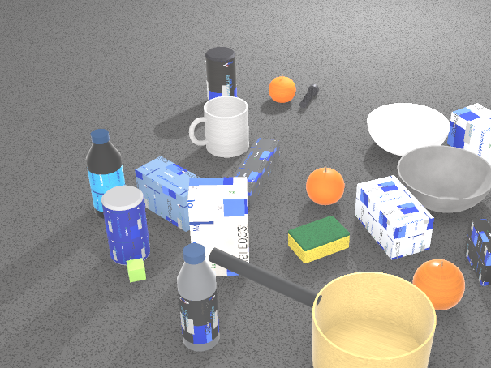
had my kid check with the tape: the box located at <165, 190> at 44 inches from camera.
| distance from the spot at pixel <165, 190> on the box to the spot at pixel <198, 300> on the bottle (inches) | 11 |
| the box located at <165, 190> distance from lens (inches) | 44 |
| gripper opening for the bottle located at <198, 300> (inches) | 2 |
